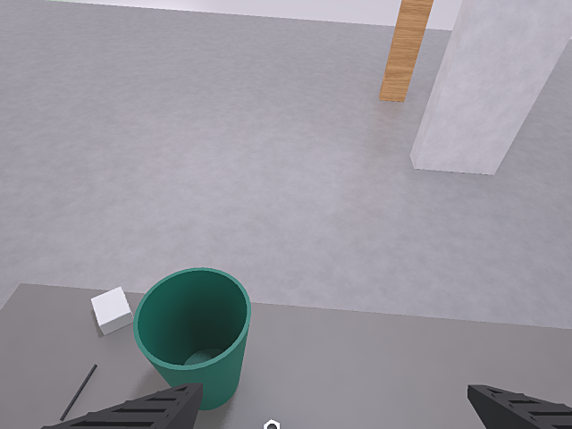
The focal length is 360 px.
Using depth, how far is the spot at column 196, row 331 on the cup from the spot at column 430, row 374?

225 mm

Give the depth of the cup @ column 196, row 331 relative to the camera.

326 mm

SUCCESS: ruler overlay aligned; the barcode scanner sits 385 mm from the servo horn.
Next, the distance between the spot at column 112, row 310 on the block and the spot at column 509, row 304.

1481 mm

